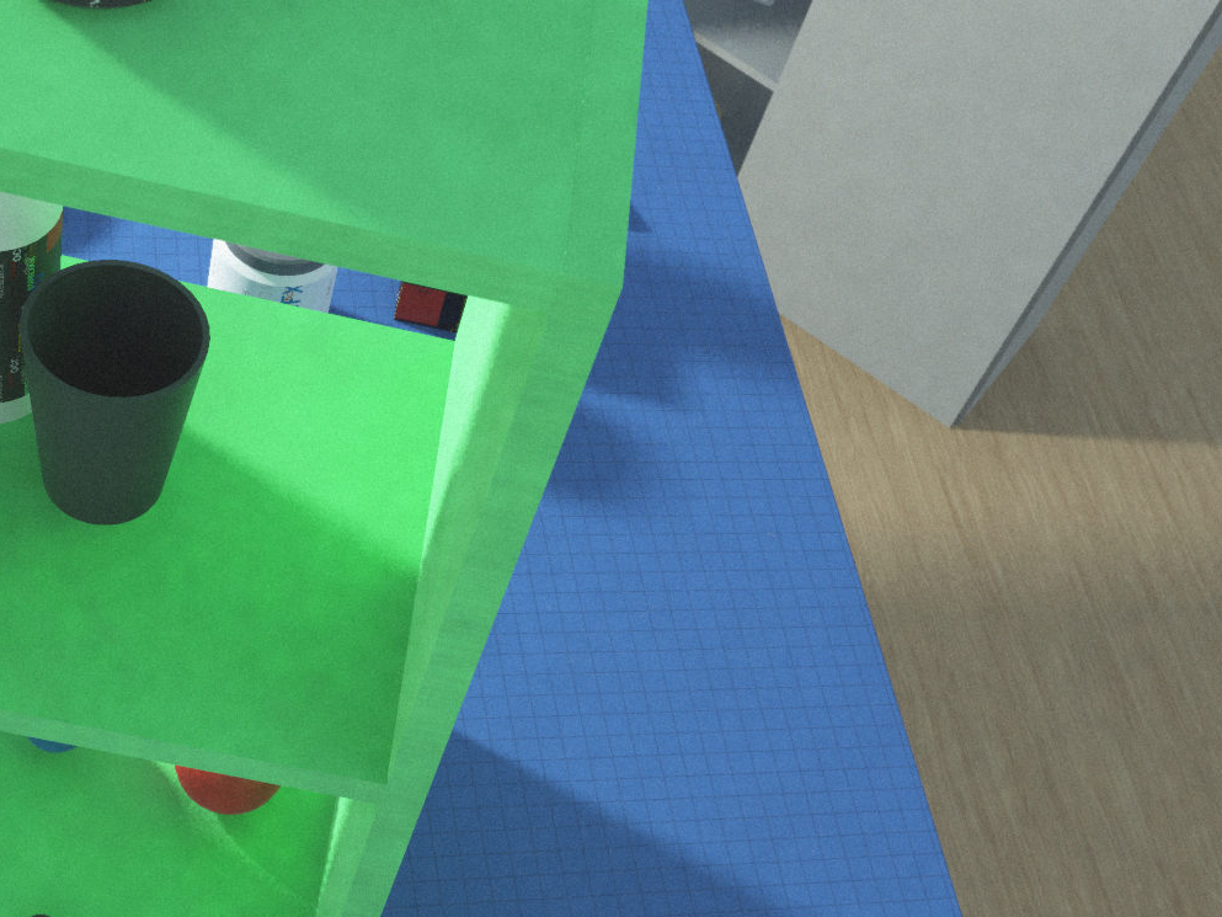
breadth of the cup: 7 cm
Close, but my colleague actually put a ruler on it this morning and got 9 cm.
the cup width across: 9 cm
